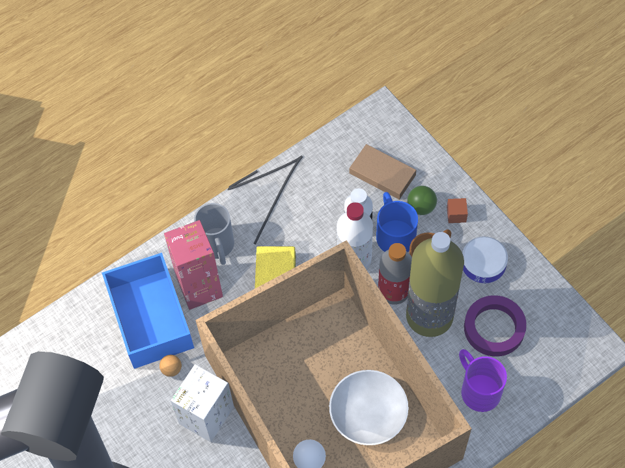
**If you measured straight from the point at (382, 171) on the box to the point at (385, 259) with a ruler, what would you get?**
approximately 0.3 meters

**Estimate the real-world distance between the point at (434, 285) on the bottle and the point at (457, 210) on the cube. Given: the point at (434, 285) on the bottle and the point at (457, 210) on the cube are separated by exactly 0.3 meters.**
0.3 meters

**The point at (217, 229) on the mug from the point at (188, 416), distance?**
approximately 0.4 meters

